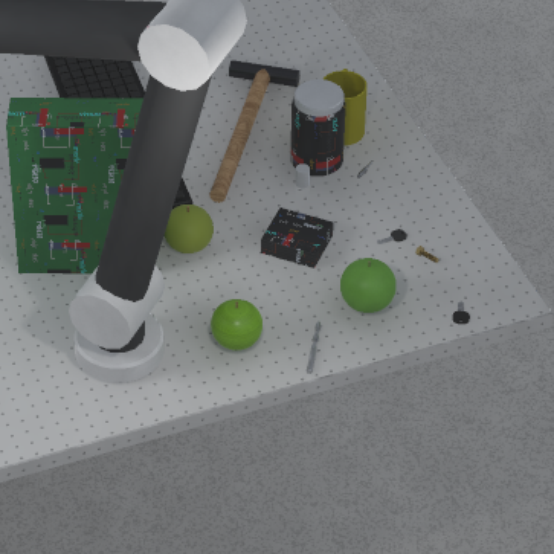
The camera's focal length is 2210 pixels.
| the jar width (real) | 0.08 m |
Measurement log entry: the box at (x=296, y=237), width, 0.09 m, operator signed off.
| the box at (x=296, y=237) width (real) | 0.09 m |
